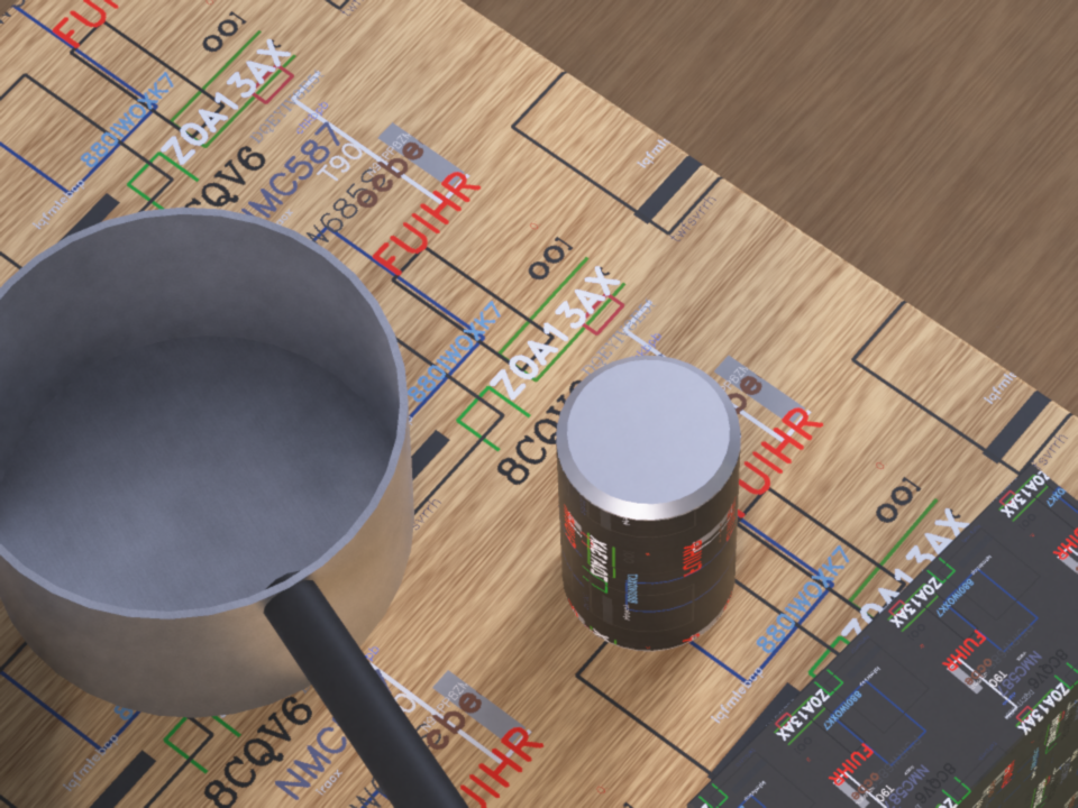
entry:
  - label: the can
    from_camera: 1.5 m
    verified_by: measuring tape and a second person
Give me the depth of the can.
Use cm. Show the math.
Distance = 150.0 cm (given)
No estimate is needed, so the answer is 150.0 cm.
